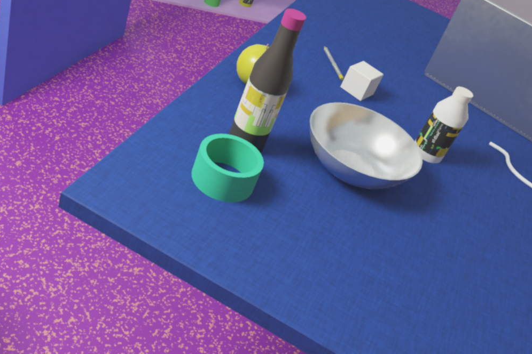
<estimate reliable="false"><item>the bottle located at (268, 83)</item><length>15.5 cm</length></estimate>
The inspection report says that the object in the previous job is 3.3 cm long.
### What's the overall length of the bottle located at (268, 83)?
Approximately 21.1 cm

